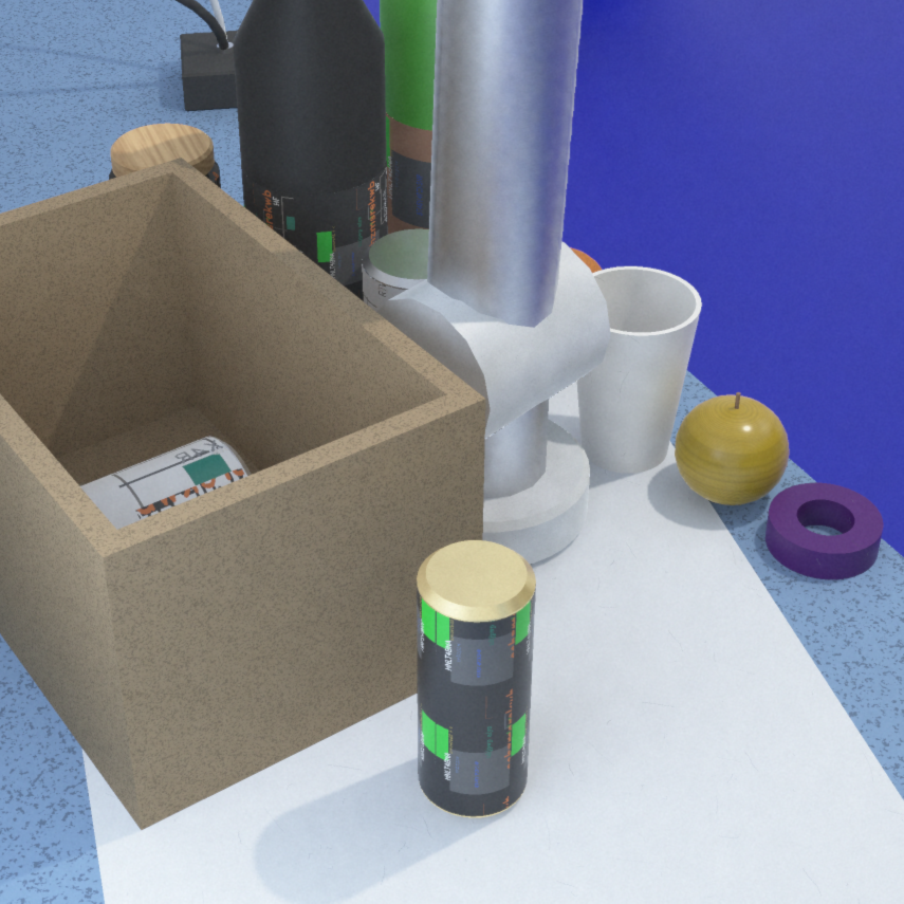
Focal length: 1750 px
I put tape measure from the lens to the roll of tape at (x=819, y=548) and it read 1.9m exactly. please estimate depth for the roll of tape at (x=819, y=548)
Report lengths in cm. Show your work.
Depth = 190.0 cm (given)
So the depth is 190.0 cm.
